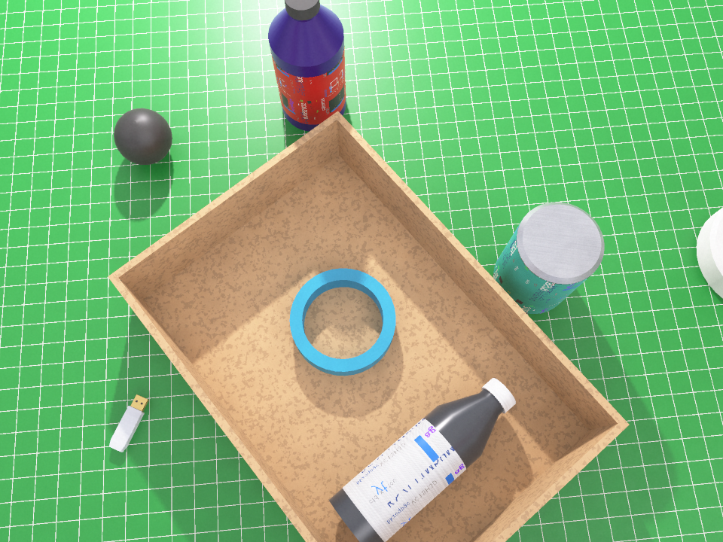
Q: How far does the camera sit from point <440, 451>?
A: Roughly 0.556 m
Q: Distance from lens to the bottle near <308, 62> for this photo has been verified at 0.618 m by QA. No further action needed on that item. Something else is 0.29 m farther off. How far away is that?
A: 0.908 m
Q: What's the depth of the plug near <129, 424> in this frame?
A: Roughly 0.629 m
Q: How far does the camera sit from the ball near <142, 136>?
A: Roughly 0.671 m
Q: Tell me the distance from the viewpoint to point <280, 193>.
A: Roughly 0.696 m
